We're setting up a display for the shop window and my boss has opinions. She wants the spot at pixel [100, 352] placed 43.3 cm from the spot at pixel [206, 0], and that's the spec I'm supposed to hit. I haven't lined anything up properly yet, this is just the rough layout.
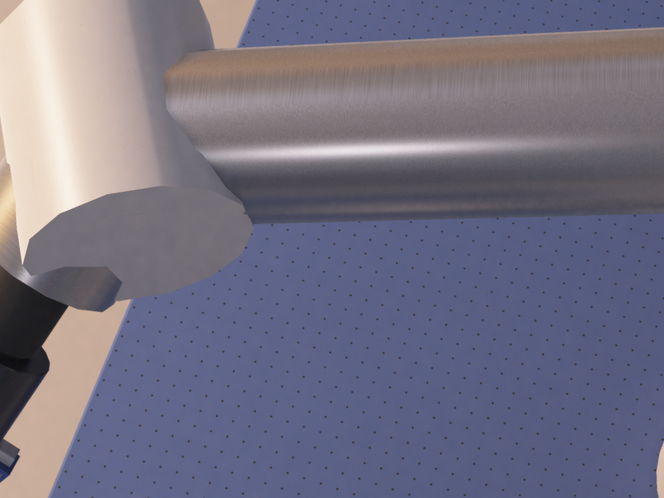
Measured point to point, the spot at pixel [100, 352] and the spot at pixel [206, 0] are 48 cm apart.
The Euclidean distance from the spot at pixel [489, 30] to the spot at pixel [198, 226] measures 52.7 cm.
